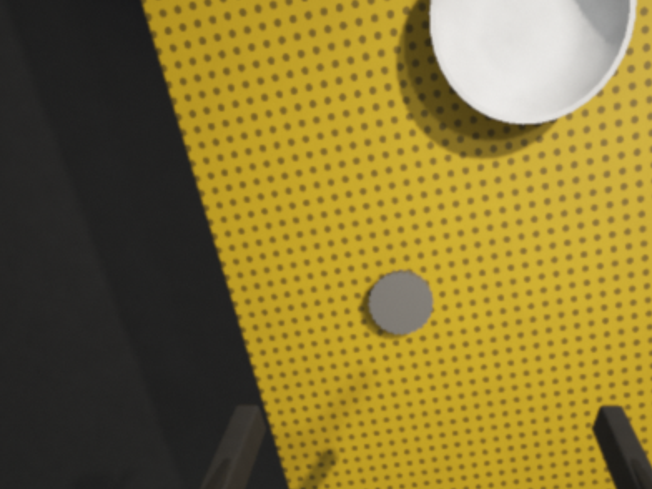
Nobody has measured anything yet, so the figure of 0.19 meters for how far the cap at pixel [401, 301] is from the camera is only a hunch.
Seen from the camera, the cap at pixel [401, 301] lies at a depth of 0.294 meters.
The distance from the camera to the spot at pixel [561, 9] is 0.254 meters.
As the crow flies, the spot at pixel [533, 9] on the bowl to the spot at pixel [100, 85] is 1.234 meters.
